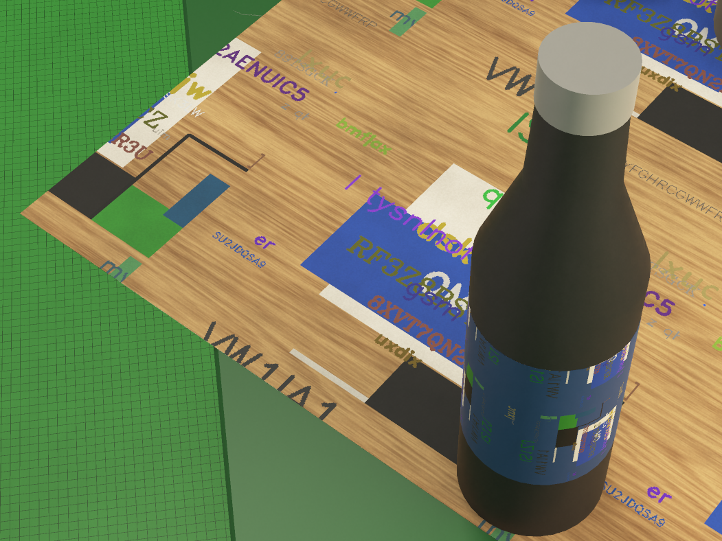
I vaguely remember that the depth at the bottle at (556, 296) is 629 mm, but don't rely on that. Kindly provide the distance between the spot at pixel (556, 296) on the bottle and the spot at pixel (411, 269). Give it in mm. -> Estimated: 202 mm.
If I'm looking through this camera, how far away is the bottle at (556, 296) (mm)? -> The bottle at (556, 296) sits about 496 mm away.
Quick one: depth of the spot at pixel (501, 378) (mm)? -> The depth is 536 mm.
